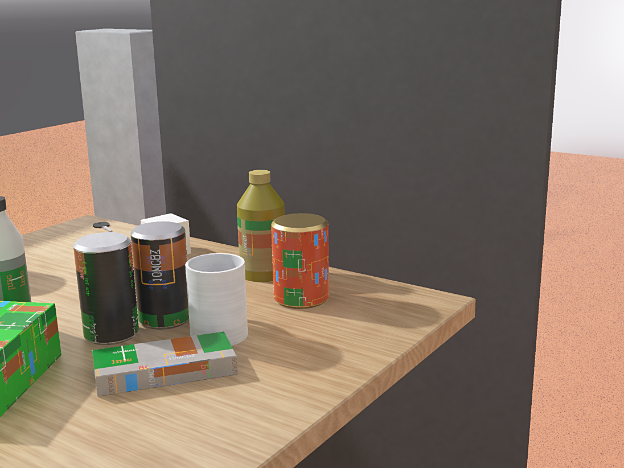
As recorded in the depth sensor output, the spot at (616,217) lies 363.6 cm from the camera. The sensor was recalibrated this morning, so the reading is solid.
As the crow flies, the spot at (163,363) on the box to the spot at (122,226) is 57.3 cm.
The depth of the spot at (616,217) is 363.6 cm.
